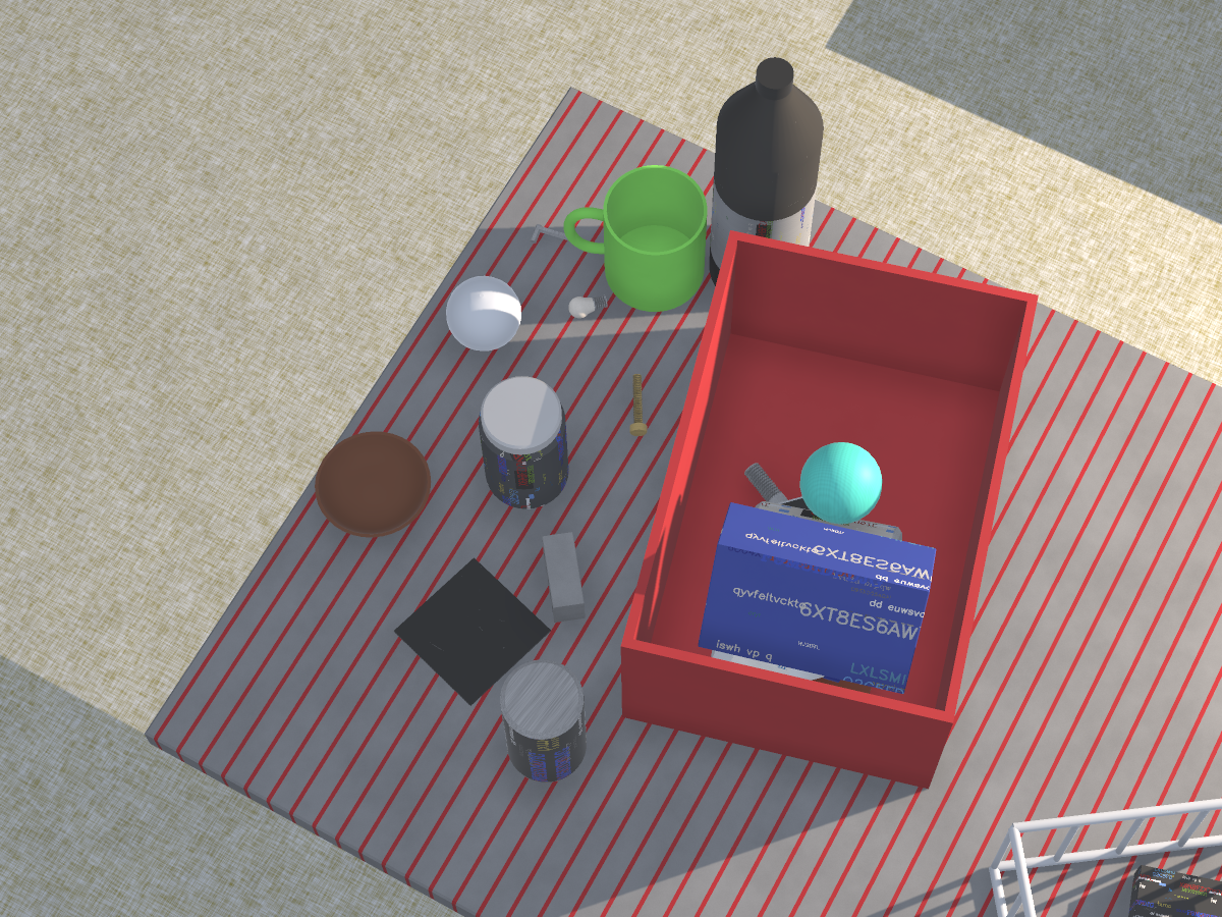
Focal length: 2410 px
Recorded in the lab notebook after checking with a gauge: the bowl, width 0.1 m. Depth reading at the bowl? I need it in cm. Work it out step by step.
Actual span = 10.0 cm, as given
Edge pixels: (321, 510), (424, 458)
Span in the image = √((424 - 321)² + (510 - 458)²) = 115 px
Distance = focal length × actual span / span in the image = 2410 × 10.0 / 115 = 209.6 cm
